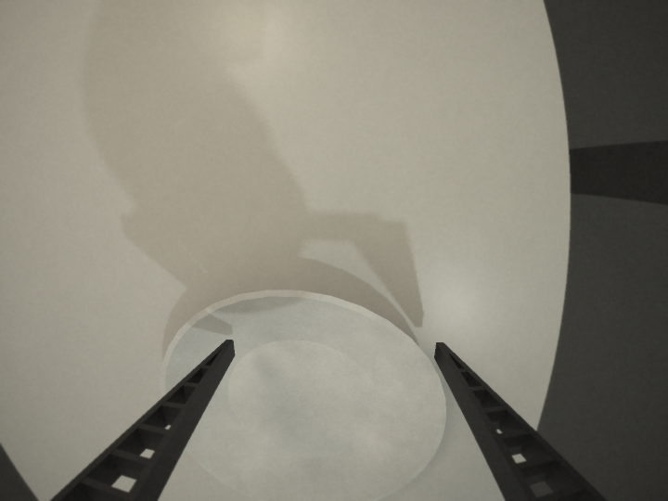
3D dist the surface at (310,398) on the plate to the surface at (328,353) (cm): 3
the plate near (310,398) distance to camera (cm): 17
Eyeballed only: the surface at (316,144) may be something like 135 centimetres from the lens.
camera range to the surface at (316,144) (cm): 15
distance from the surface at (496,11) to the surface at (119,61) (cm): 21
